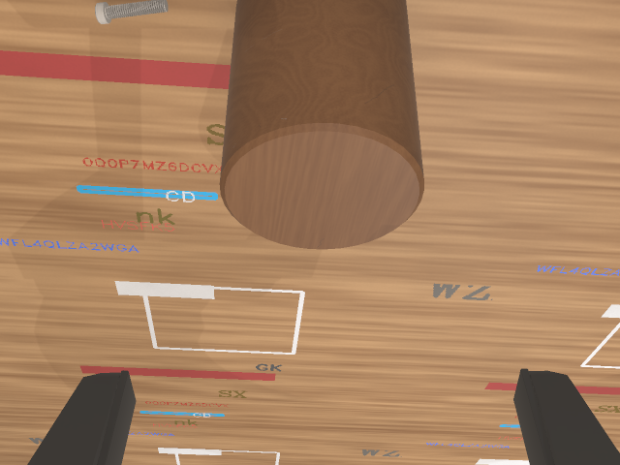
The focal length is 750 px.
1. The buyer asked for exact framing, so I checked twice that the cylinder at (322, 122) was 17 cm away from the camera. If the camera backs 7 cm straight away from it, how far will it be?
24 cm
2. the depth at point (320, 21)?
18.9 cm
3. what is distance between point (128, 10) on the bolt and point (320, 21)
6.8 cm
